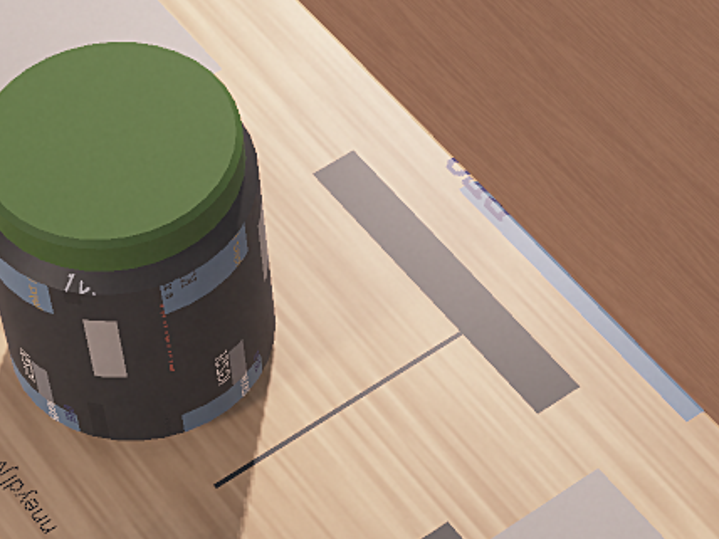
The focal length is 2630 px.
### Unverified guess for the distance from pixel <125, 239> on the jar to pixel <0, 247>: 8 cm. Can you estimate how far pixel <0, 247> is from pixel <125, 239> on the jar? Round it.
The 3D distance between pixel <125, 239> on the jar and pixel <0, 247> comes to 5 cm.

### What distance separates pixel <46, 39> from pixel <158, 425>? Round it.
Pixel <46, 39> and pixel <158, 425> are 19 cm apart.

